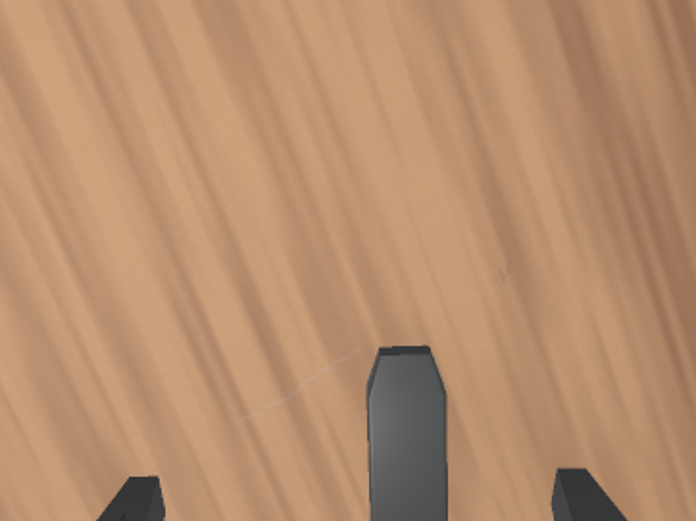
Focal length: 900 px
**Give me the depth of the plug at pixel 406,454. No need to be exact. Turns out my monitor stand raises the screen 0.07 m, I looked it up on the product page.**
0.13 m from the camera.

